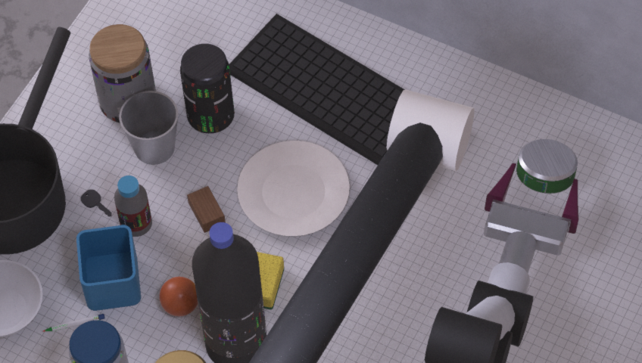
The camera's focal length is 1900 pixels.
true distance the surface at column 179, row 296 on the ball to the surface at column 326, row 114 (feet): 1.3
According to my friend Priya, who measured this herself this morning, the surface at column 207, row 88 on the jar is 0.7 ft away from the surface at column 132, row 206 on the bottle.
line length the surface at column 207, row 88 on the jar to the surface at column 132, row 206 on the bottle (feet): 0.7
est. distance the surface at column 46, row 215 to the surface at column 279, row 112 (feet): 1.4
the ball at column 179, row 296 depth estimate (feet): 9.1
